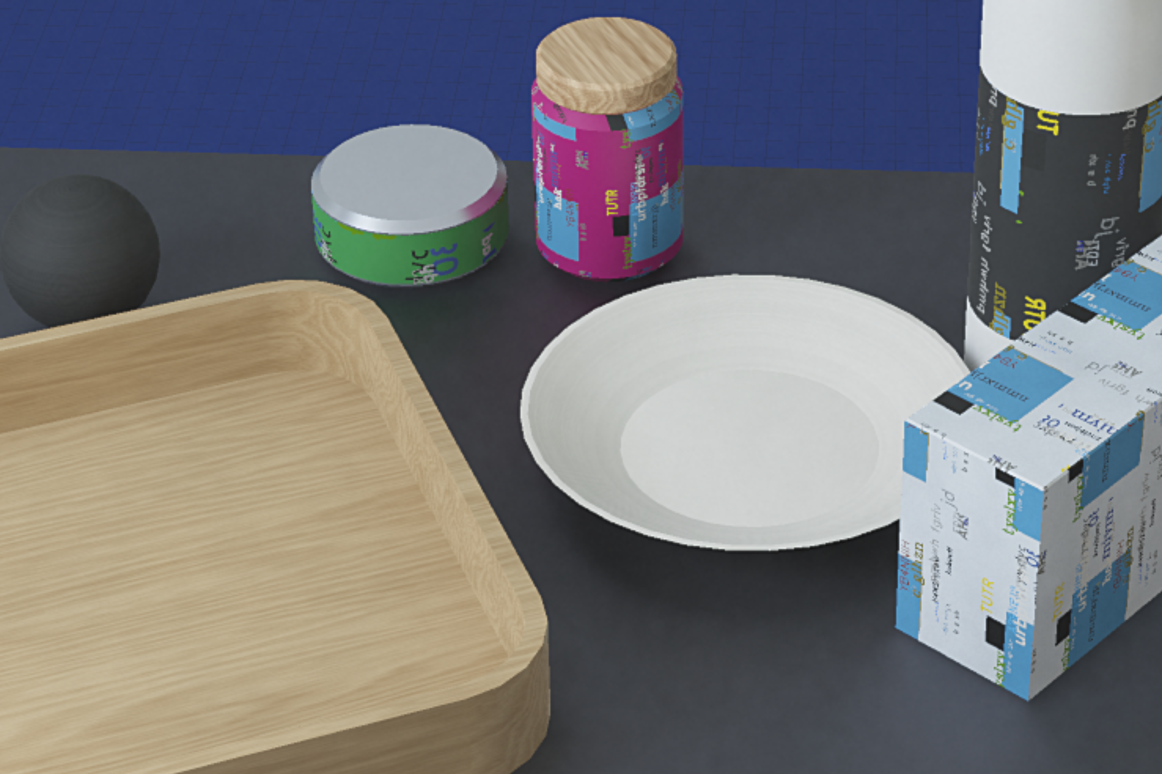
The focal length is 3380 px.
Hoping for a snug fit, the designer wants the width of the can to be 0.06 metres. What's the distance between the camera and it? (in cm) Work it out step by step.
Actual size ≈ 8.3 cm
Endpoints: (314, 210), (507, 202)
Size in pixels = √((507 − 314)² + (210 − 202)²) = 193 px
Depth = focal length × actual size ÷ size in pixels = 3380 × 8.3 ÷ 193 = 145.4 cm
